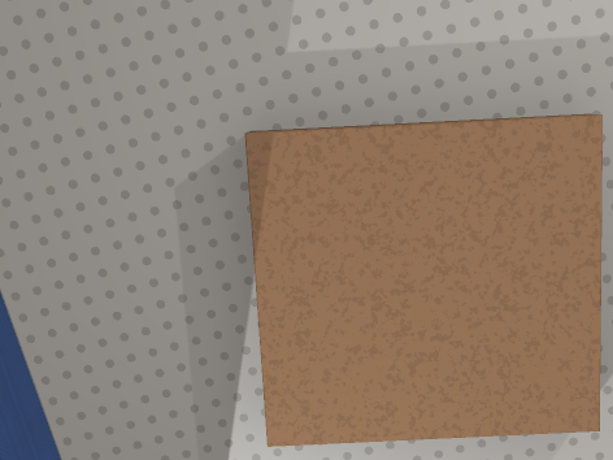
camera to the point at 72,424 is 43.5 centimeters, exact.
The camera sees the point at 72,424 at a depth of 43.5 centimeters.
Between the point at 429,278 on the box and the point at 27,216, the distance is 24.8 centimeters.
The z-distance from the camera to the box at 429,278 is 37.9 centimeters.
